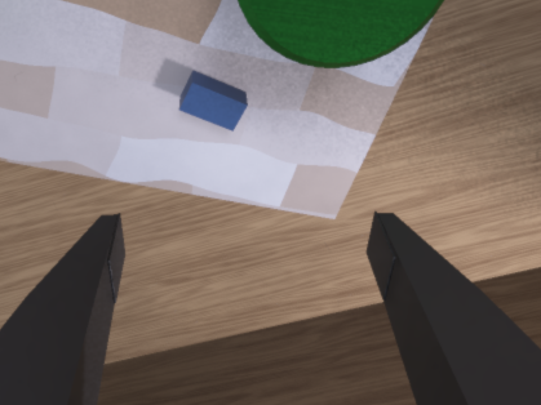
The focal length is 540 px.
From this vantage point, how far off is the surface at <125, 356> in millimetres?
467 millimetres.
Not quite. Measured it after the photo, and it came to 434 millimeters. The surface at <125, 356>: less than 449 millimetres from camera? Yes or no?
Yes
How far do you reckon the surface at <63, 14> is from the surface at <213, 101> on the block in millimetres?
I get 86 millimetres.
